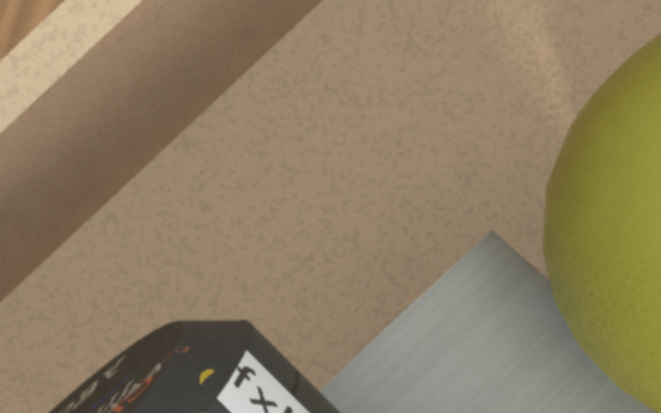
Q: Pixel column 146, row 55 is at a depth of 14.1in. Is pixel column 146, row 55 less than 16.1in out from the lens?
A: Yep
